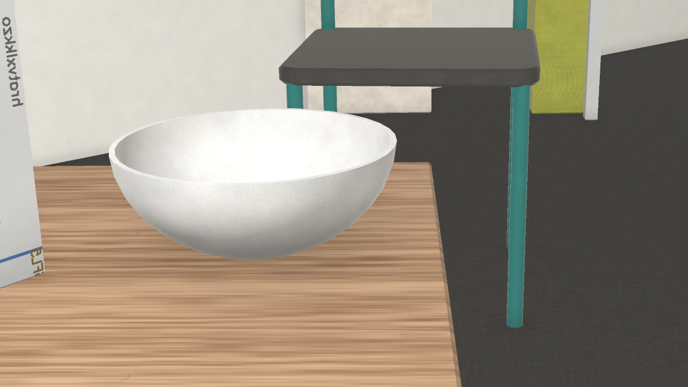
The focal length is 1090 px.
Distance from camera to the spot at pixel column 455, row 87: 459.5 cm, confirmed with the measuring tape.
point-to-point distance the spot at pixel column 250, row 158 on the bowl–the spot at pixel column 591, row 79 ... 337 cm
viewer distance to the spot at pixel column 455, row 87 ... 459.5 cm
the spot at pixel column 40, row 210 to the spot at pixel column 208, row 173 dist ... 12.5 cm
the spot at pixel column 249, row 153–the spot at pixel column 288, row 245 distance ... 14.5 cm
